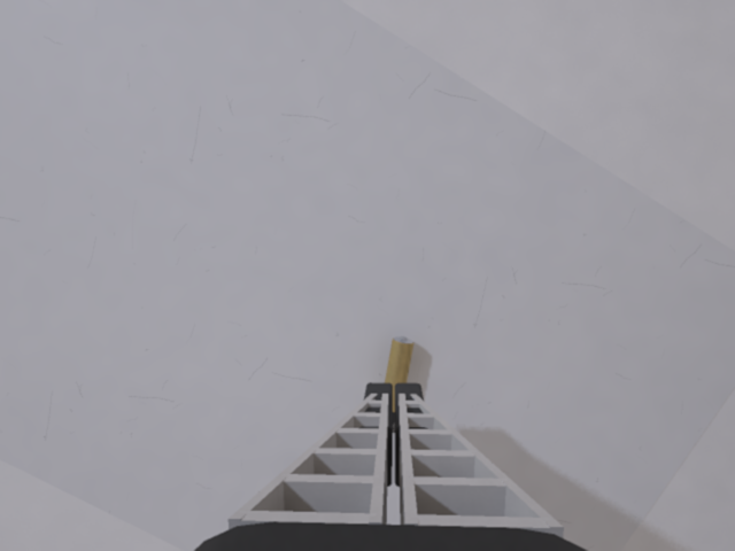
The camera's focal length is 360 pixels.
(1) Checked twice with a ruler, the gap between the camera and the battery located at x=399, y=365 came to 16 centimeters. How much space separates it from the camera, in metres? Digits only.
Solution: 0.16
